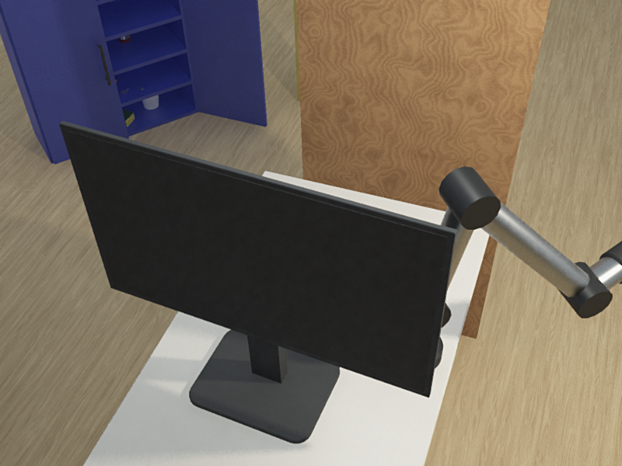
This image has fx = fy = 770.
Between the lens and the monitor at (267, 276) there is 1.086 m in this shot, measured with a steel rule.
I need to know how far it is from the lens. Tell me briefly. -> The camera is separated from the monitor at (267, 276) by 1.086 m.
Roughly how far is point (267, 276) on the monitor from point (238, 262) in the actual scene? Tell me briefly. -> The Euclidean distance from point (267, 276) on the monitor to point (238, 262) measures 0.047 m.
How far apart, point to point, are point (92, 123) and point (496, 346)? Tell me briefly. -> A string stretched from point (92, 123) to point (496, 346) would measure 1.616 m.
